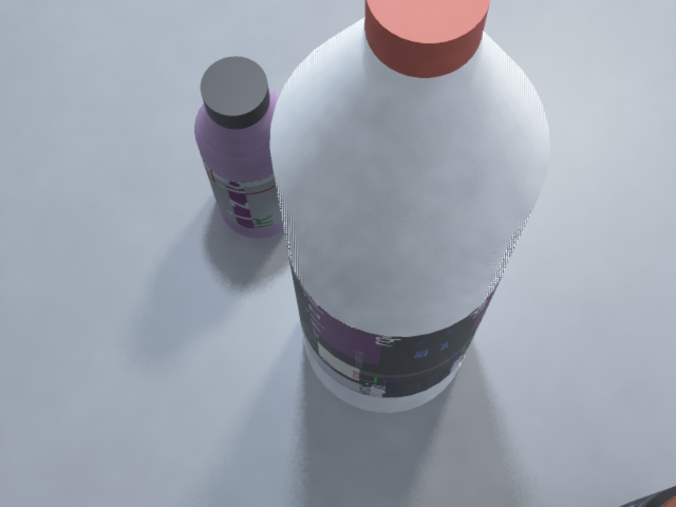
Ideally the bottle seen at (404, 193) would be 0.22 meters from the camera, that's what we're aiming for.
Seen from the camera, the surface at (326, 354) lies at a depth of 0.434 meters.
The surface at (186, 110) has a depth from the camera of 0.57 meters.
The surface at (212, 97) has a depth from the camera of 0.427 meters.
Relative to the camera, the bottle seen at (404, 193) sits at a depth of 0.269 meters.
